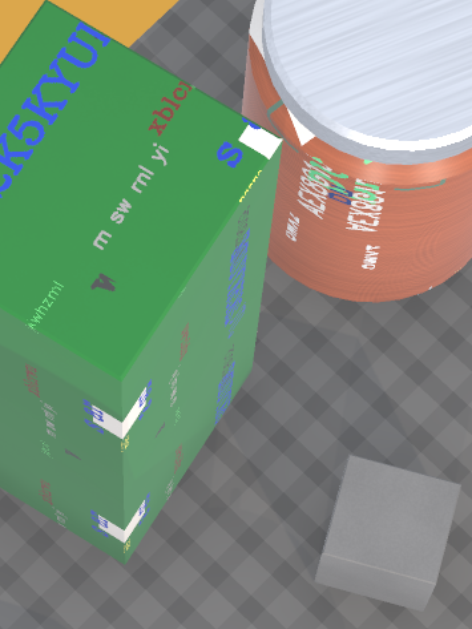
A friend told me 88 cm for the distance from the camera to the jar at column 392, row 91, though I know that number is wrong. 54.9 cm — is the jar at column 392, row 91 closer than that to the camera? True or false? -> false
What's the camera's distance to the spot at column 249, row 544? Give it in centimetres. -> 88.8 cm
